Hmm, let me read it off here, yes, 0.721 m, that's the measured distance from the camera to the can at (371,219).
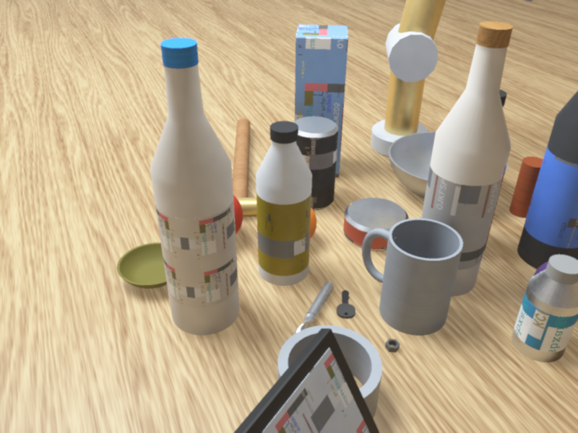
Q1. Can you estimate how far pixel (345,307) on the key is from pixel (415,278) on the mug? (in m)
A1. 0.104 m

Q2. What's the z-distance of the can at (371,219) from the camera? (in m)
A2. 0.721 m

